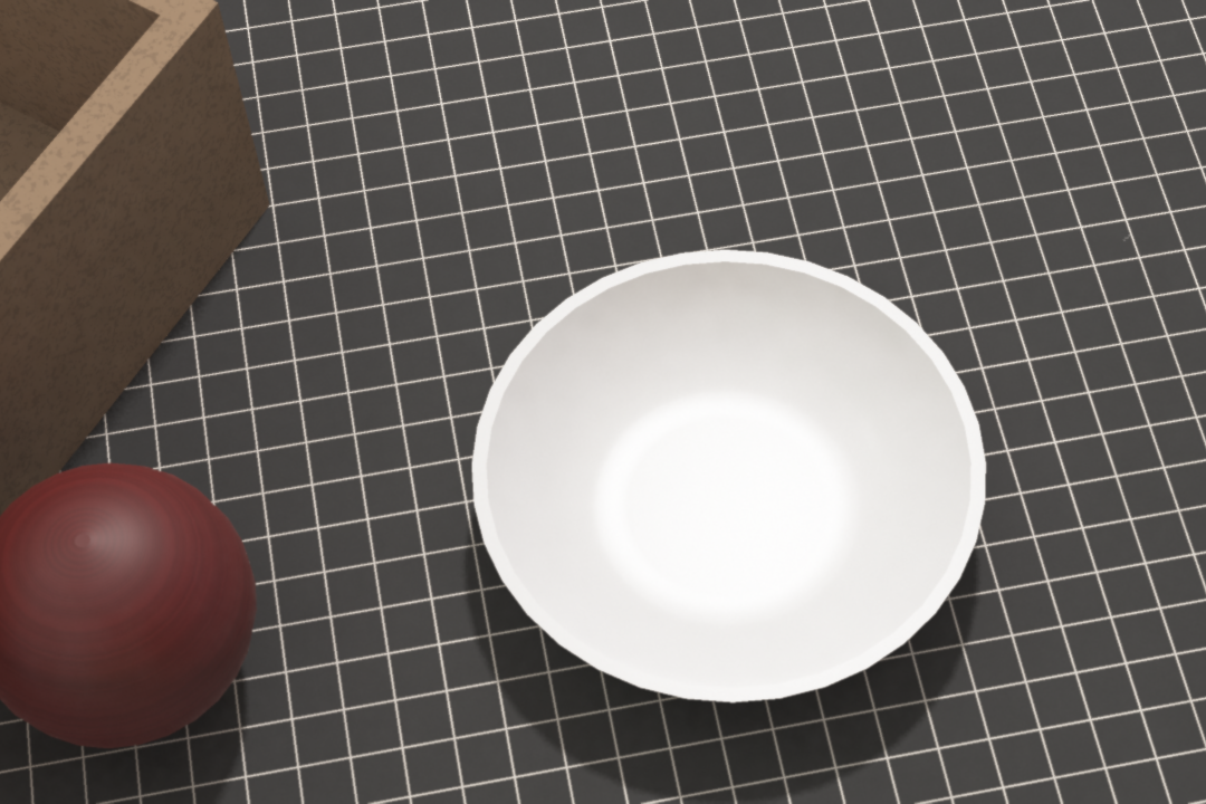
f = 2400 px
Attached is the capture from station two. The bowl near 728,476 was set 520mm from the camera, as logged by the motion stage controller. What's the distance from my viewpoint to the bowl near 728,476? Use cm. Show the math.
Distance ≈ 52.0 cm (your figure)
No estimate is needed, so the answer is 52.0 cm.
